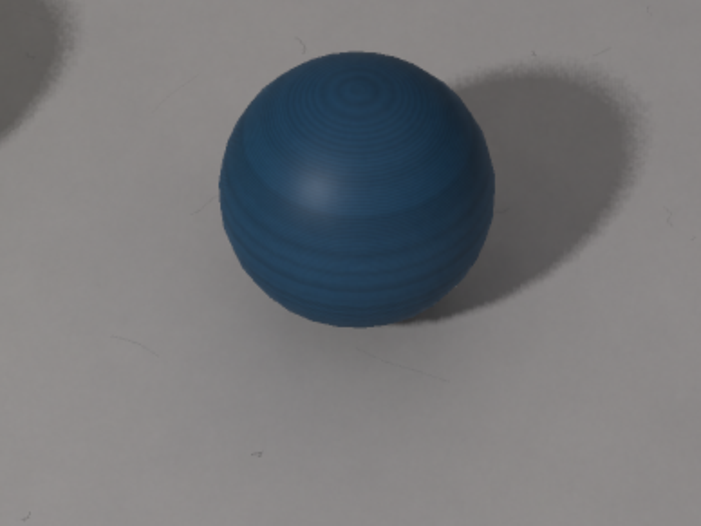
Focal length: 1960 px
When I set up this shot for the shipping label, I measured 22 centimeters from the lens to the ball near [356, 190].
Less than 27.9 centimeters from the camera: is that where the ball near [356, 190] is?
Yes.
